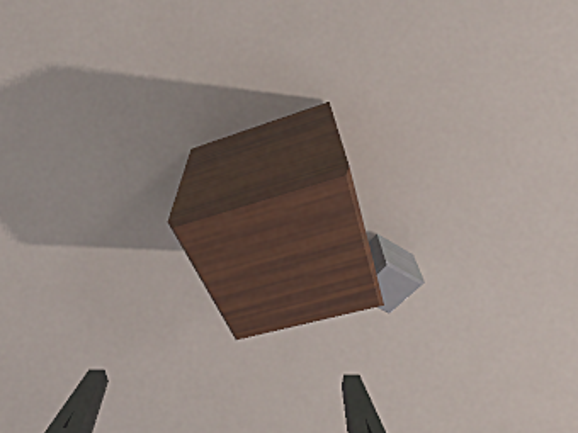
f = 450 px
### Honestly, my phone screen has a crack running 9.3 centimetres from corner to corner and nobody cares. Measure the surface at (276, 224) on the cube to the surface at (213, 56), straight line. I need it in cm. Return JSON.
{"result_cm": 5.9}

